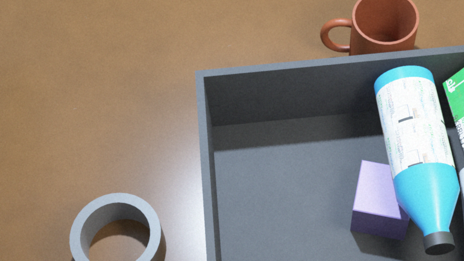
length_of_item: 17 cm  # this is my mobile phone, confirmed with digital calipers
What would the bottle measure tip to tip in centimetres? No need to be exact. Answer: Around 21 cm
